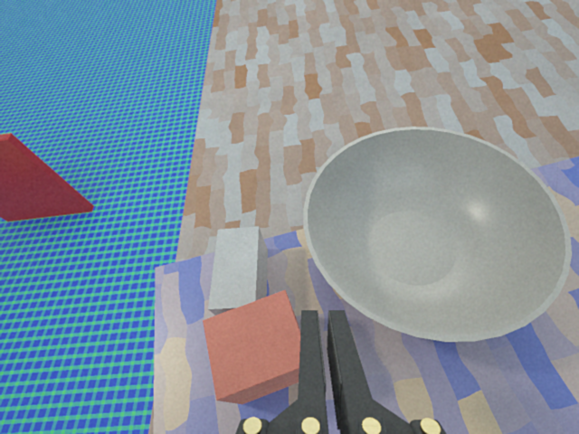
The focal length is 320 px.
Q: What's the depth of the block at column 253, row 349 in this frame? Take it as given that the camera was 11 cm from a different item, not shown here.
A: Its depth is about 17.6 cm.
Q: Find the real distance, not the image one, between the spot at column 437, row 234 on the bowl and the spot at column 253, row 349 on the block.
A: It's about 17.1 cm.
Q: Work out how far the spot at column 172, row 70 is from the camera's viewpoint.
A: It's 203.8 cm away.
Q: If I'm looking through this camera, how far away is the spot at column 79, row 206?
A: Close to 142.9 cm.
